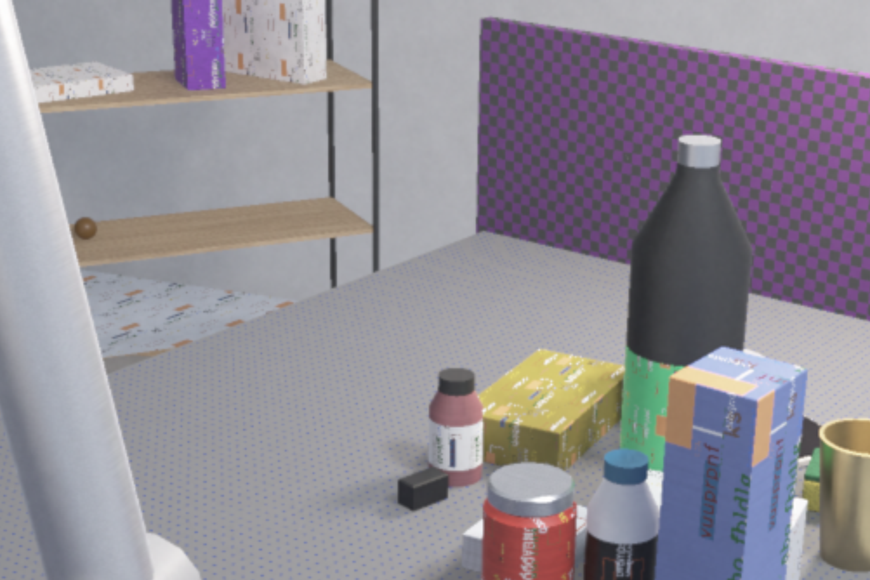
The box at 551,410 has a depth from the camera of 1385 millimetres.
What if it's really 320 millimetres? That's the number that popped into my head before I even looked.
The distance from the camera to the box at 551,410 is 1385 millimetres.
